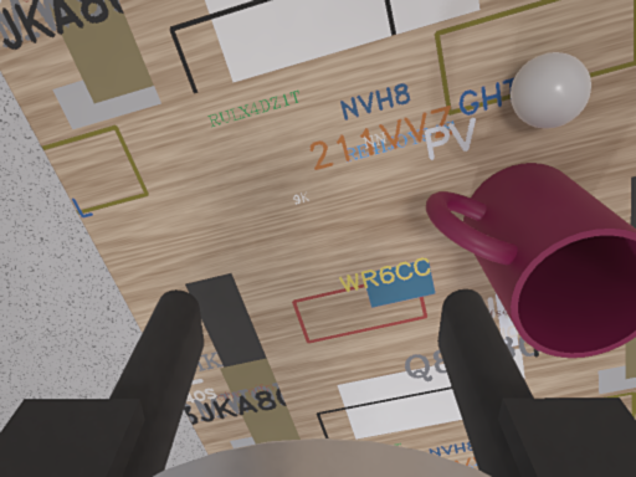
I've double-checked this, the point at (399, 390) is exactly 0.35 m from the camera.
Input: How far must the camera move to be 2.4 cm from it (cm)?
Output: 32.6 cm
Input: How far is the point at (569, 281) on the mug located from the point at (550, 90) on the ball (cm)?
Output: Roughly 10.6 cm
